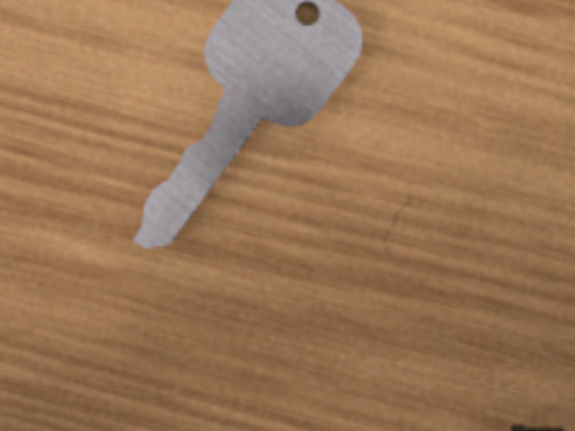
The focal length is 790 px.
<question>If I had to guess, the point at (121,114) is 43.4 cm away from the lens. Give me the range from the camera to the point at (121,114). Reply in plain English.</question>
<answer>Its depth is about 13.7 cm.</answer>
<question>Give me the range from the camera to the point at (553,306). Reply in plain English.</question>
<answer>It's 13.9 cm away.</answer>
